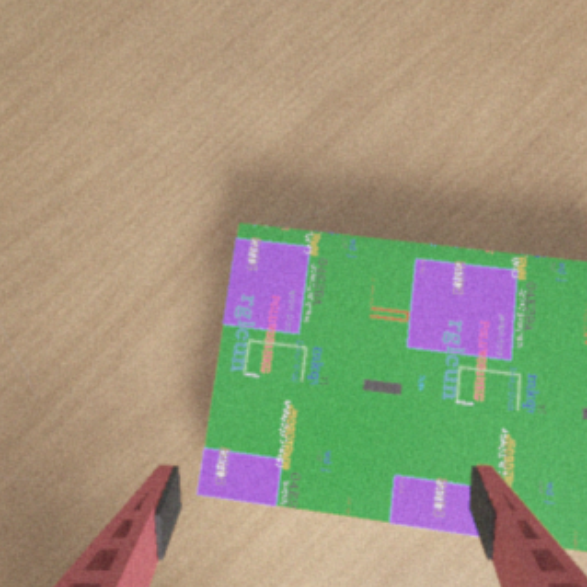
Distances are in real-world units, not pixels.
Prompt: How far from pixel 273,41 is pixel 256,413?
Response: Roughly 19.1 centimetres.

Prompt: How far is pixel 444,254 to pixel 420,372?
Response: Roughly 5.4 centimetres.

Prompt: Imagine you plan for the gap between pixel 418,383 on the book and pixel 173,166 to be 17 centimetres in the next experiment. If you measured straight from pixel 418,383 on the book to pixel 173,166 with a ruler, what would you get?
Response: Roughly 16.4 centimetres.

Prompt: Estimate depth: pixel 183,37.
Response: Roughly 30.7 centimetres.

